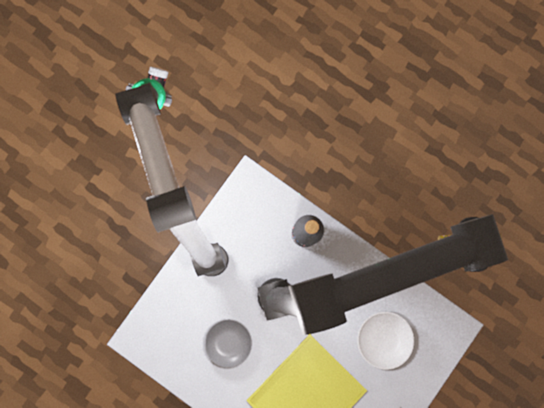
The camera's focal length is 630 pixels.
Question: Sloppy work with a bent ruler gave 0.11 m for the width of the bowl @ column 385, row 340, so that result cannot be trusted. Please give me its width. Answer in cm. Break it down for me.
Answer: Depth: about 168.9 cm
Edge pixels: (358, 340), (413, 340)
Span in pixels = 413 - 358 = 55 px
True span = depth * span in pixels / focal length = 168.9 * 55 / 630 = 14.7 cm
